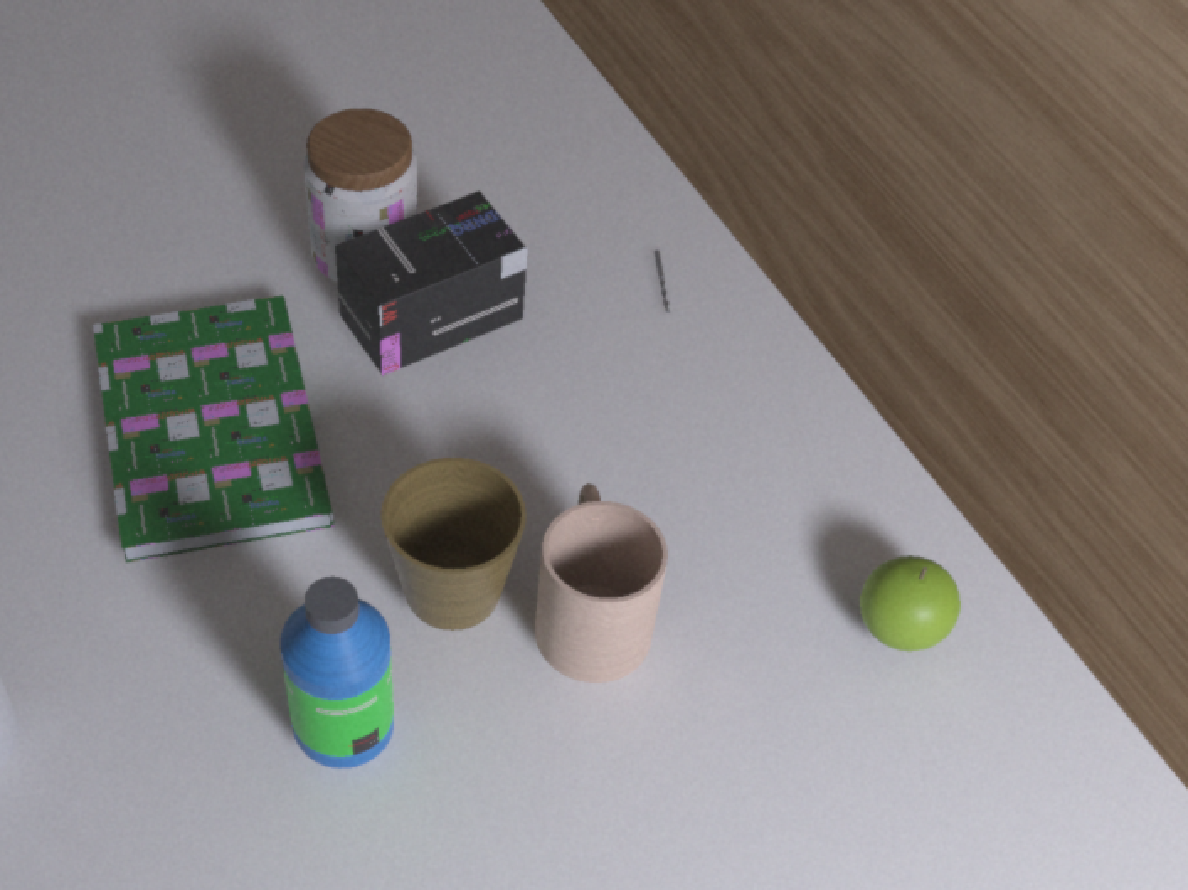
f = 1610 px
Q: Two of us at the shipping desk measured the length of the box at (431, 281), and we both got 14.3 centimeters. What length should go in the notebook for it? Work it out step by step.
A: Real size = 14.3 cm (as stated)
Answer: 14.3 cm
